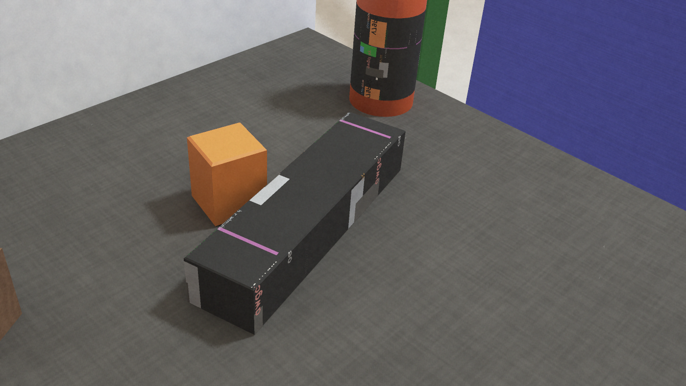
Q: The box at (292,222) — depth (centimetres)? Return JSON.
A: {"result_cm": 41.3}
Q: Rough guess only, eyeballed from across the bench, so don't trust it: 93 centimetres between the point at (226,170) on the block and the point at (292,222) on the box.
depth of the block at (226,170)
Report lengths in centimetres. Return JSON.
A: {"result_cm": 43.7}
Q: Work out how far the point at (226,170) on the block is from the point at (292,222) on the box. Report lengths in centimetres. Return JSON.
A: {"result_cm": 5.8}
